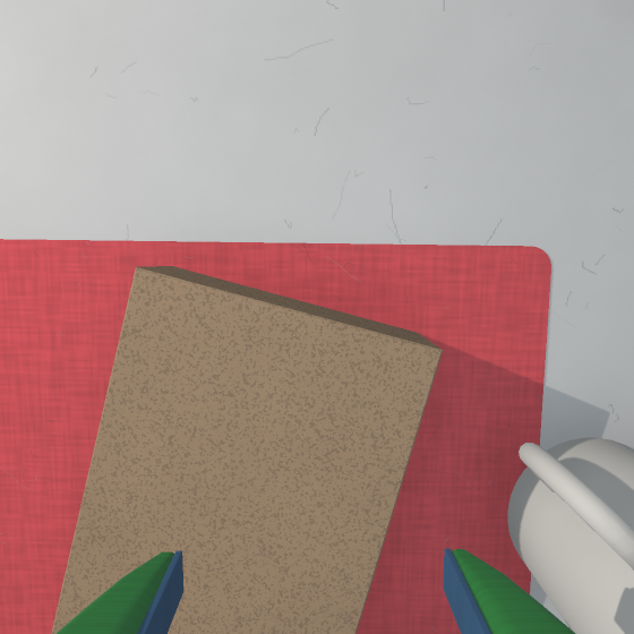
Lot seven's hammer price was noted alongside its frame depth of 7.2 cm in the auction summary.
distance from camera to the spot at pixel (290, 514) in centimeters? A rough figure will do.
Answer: 21
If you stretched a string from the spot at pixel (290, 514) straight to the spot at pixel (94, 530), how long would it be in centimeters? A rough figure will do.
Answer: 8
